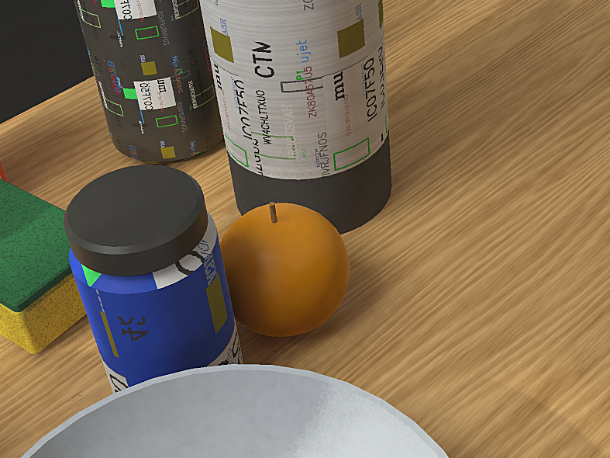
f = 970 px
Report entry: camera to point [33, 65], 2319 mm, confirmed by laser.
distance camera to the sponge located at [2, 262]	554 mm
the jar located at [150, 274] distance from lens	439 mm
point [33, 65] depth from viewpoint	2319 mm
